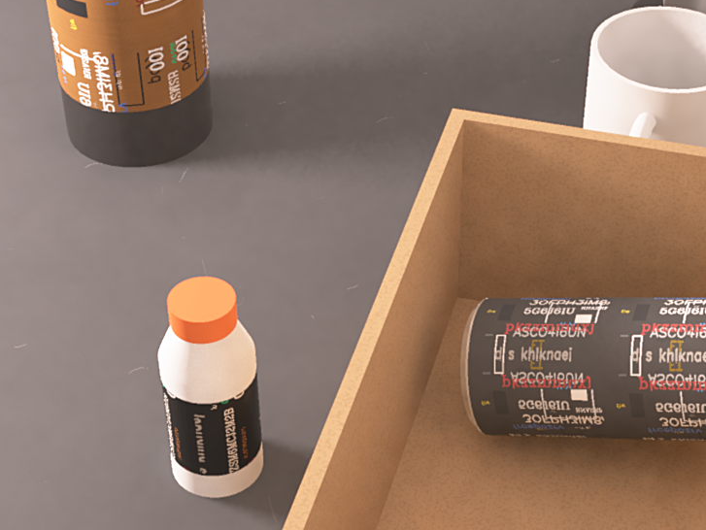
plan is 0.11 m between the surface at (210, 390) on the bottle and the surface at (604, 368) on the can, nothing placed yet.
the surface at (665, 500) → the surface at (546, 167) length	0.171 m.
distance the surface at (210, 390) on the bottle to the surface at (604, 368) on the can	0.177 m.
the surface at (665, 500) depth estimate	0.783 m.
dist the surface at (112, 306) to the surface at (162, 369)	0.151 m.
